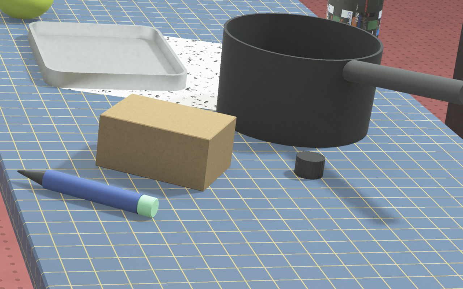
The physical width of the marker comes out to 0.02 m.
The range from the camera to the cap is 1.36 m.
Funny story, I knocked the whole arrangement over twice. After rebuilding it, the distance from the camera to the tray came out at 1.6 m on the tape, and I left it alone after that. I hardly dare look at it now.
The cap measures 0.03 m across.
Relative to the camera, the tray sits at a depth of 1.6 m.
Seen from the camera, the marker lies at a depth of 1.21 m.
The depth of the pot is 1.38 m.
